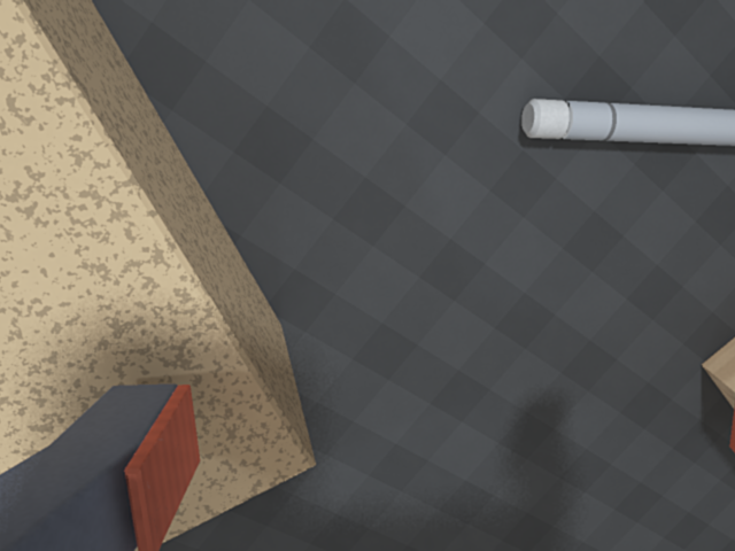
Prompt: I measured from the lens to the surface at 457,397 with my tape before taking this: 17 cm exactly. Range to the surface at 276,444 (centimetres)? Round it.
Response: The depth is 11 cm.

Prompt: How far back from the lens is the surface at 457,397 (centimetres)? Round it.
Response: The stated value is 17 cm.

